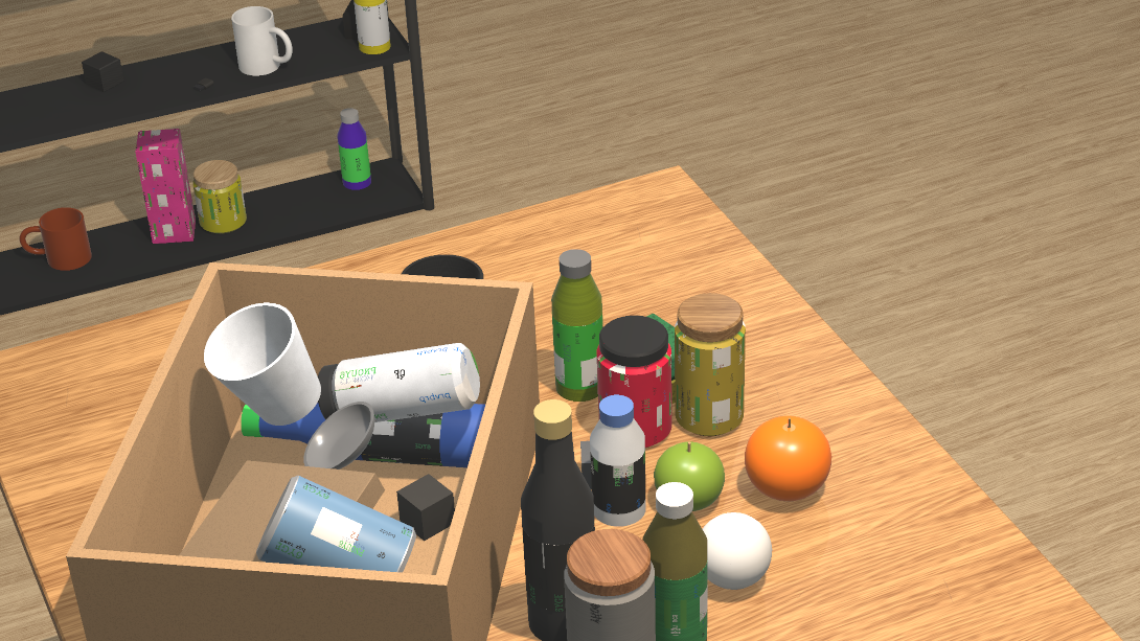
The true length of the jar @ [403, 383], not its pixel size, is 0.5 ft.
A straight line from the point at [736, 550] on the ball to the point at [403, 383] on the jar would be 1.1 ft long.
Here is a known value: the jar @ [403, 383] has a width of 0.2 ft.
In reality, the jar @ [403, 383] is 0.2 ft wide.
